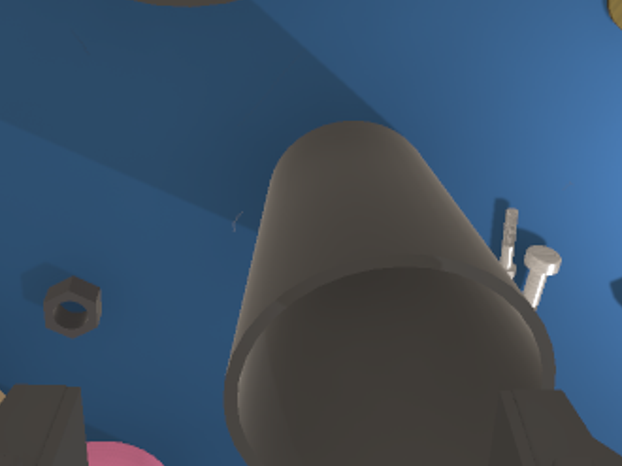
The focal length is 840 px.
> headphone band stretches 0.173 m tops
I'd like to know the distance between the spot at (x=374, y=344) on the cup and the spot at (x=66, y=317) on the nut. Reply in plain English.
The distance from the spot at (x=374, y=344) on the cup to the spot at (x=66, y=317) on the nut is 0.102 m.
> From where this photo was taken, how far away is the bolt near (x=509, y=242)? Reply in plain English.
The bolt near (x=509, y=242) is at a depth of 0.271 m.
